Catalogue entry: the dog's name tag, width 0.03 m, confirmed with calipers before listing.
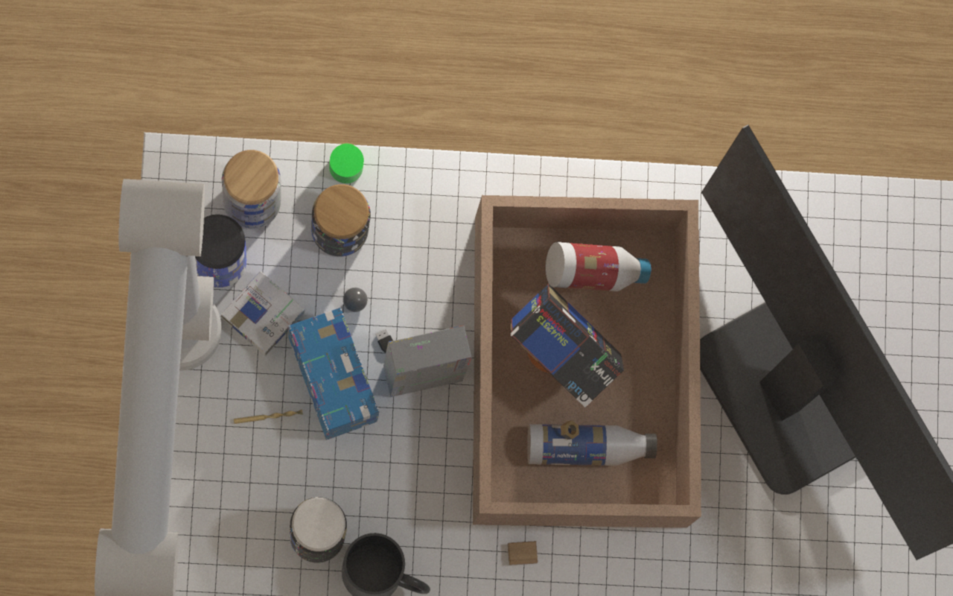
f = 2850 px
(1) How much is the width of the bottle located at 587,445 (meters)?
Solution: 0.05 m
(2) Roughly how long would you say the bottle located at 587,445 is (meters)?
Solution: 0.16 m
